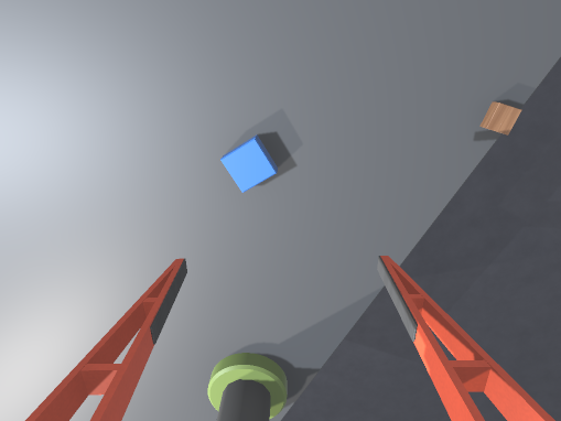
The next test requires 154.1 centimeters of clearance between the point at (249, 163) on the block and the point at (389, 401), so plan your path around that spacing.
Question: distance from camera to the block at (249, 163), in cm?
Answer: The block at (249, 163) sits about 28.5 centimeters away.

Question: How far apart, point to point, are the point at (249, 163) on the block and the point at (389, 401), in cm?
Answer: My estimate is 132.3 centimeters.

